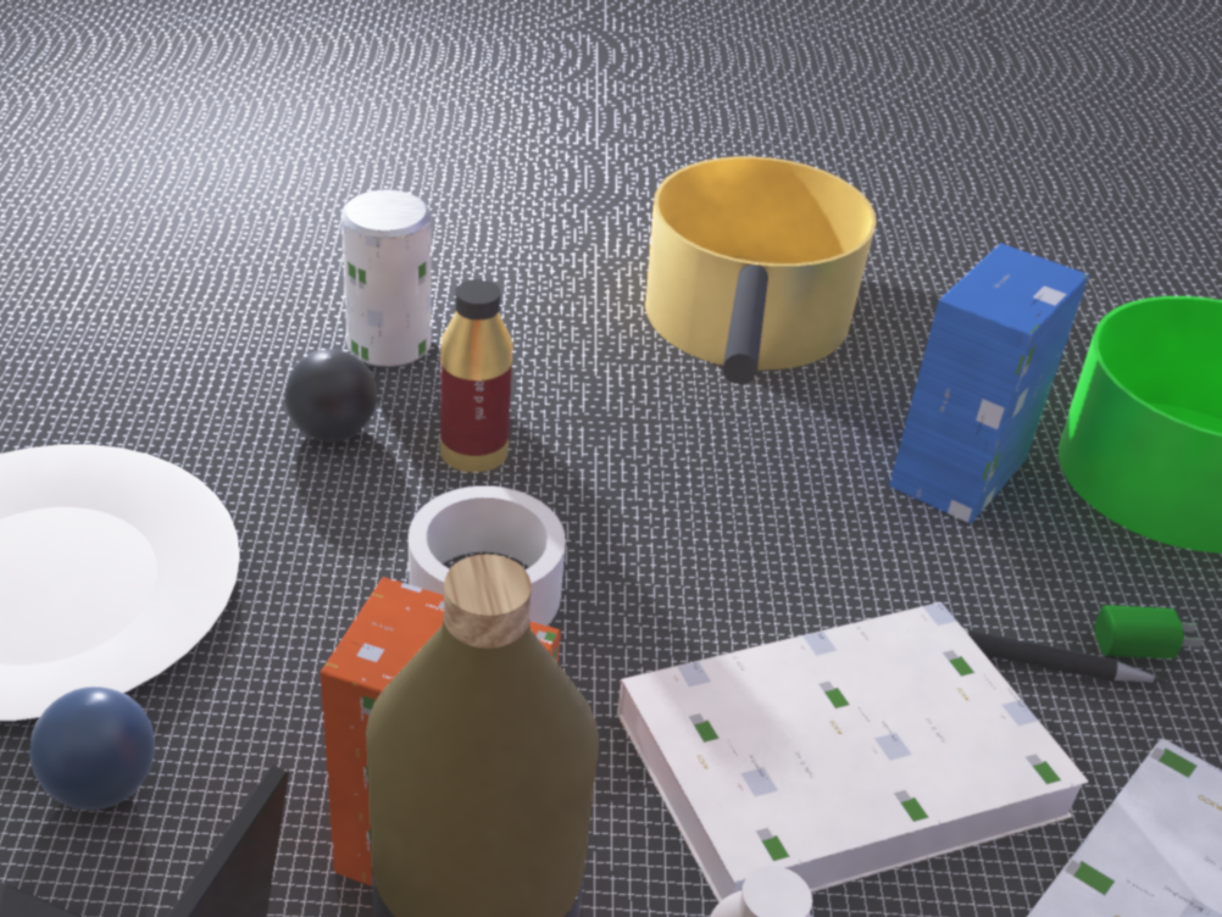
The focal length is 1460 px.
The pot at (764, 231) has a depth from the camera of 123.3 centimeters.
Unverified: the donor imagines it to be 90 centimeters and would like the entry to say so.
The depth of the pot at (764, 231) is 123.3 centimeters.
